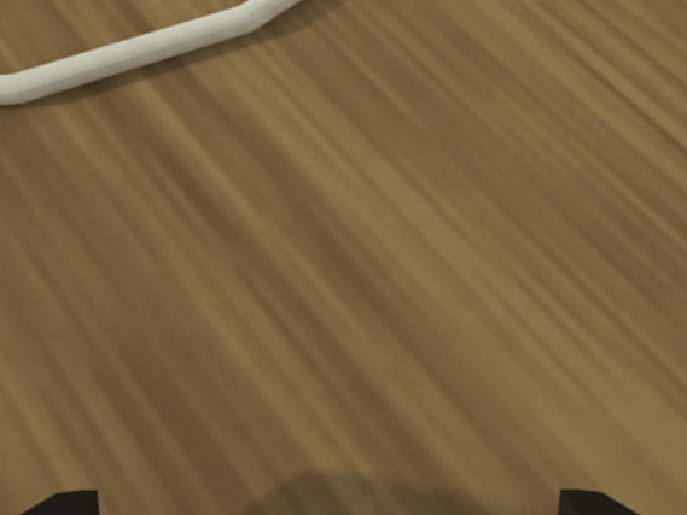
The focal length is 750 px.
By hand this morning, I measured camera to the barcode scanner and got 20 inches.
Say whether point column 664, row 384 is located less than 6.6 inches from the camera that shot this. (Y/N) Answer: Y.
